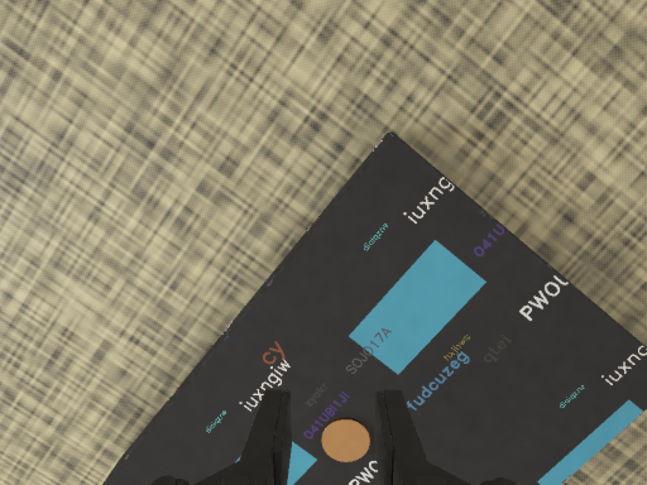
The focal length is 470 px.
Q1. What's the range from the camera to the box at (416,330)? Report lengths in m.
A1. 0.203

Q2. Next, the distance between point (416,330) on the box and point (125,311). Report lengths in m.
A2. 0.145

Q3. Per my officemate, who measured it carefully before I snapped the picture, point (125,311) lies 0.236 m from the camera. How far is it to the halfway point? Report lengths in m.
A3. 0.118

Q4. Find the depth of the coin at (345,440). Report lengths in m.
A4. 0.214

